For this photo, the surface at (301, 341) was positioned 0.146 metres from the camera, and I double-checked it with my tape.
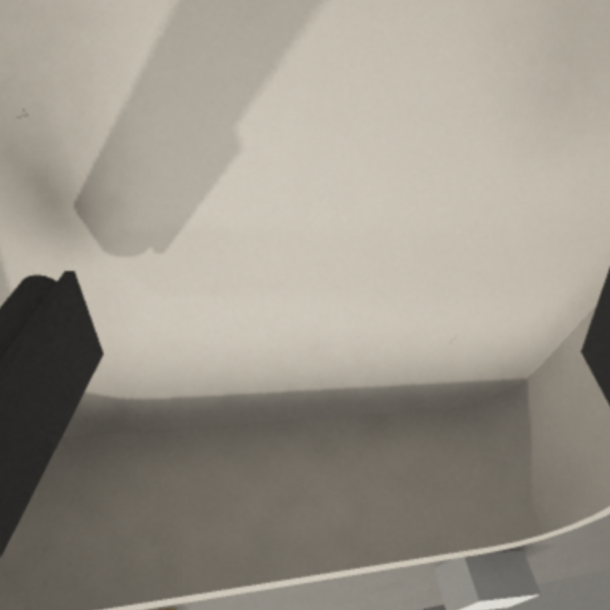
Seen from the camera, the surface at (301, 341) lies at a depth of 0.146 metres.
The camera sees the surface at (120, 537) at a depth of 0.149 metres.
